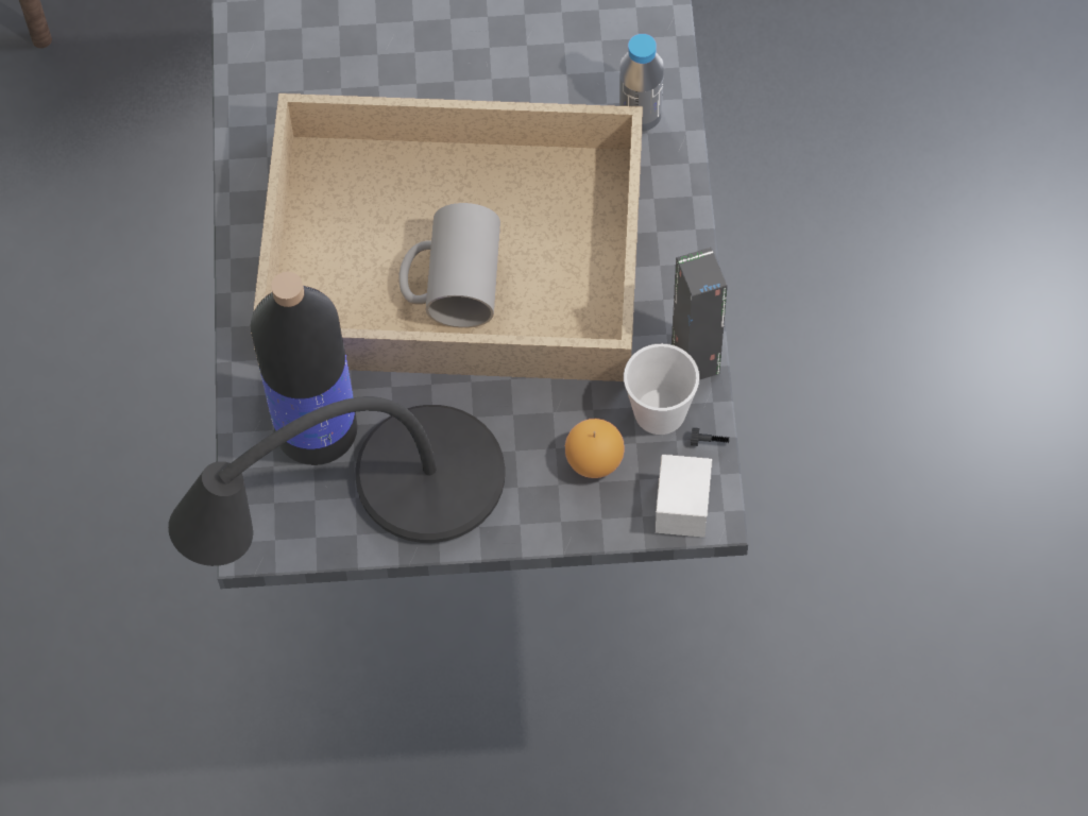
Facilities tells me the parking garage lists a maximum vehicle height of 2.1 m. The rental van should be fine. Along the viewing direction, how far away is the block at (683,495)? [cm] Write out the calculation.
Real size: about 5.1 cm
Endpoints: (657, 493), (707, 498)
Apparent size = sqrt((707 - 657)^2 + (498 - 493)^2) = 50 px
Focal length: about 2750 px
Distance from the camera = focal length * real size / apparent size = 2750 * 5.1 / 50 = 280.5 cm
